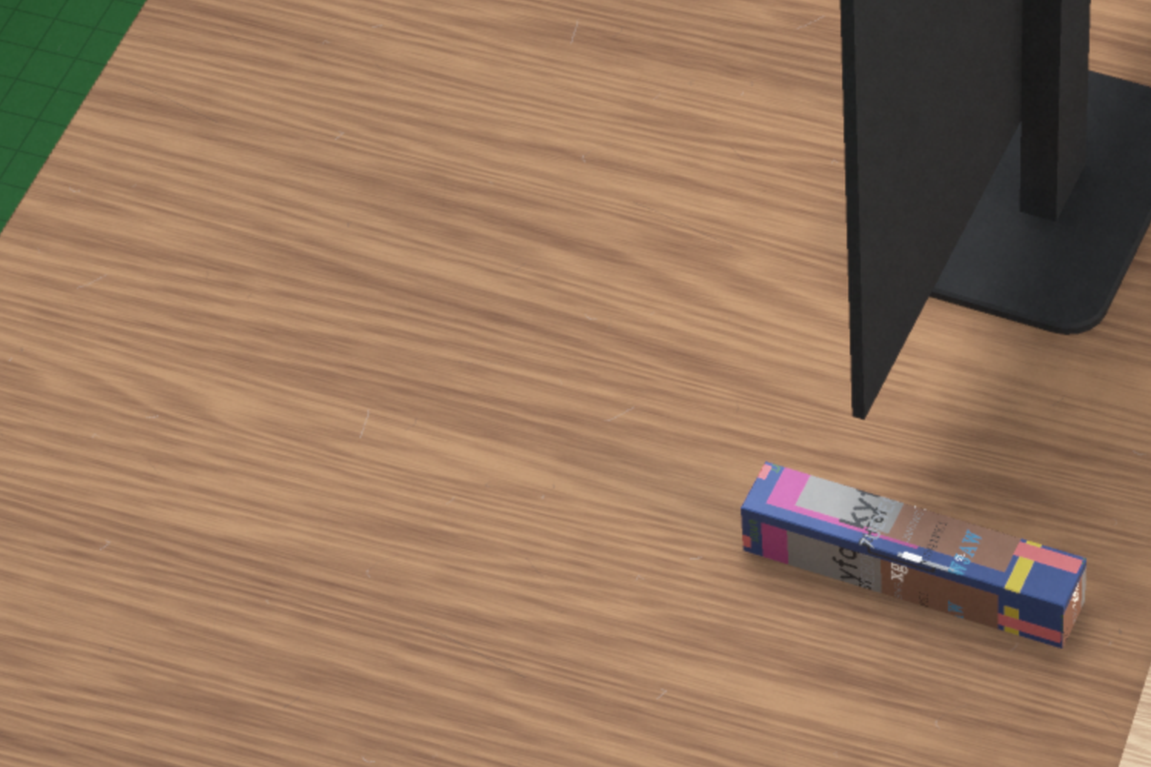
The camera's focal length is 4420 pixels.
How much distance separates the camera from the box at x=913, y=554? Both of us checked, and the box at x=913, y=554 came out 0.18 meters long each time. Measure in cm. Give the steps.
Actual span = 18.0 cm (as stated)
Edge pixels: (744, 502), (1081, 605)
Span in pixels = √((1081 - 744)² + (605 - 502)²) = 352 px
Depth = focal length × actual span / span in pixels = 4420 × 18.0 / 352 = 226.0 cm
